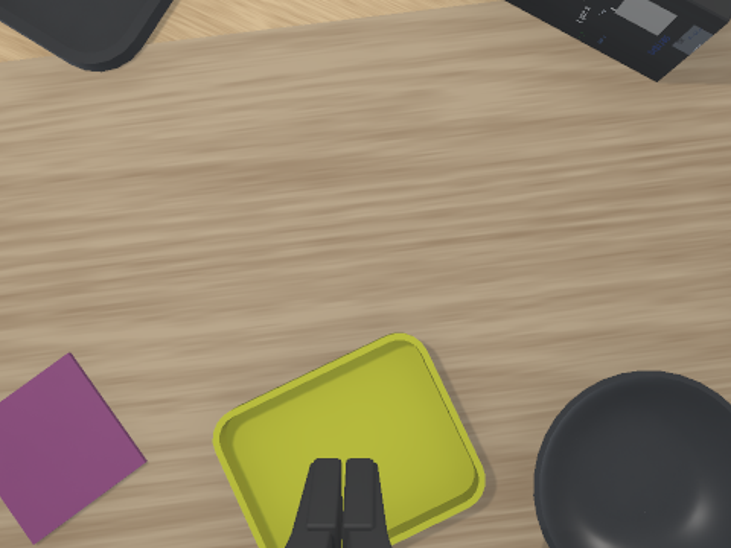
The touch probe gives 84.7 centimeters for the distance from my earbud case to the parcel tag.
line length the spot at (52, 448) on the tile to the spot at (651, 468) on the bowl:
31.3 centimeters.
